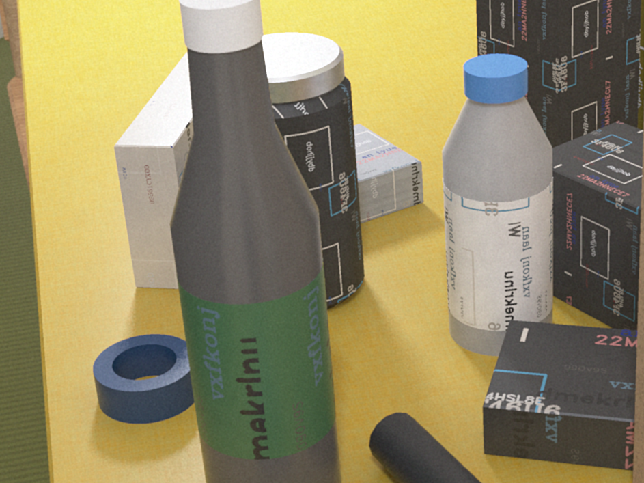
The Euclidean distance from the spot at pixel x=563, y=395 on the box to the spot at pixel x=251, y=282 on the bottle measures 17cm.
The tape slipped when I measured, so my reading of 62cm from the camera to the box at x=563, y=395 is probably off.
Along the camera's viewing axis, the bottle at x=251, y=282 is 56cm out.
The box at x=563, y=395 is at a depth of 65cm.
